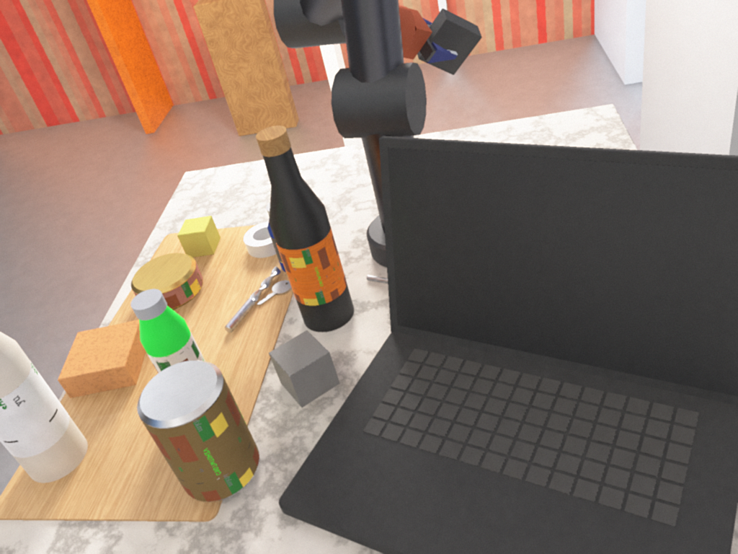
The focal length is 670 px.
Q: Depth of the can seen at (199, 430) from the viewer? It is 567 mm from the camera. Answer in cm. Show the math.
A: Depth ≈ 56.7 cm (given)
There's nothing to calculate: the depth is 56.7 cm.
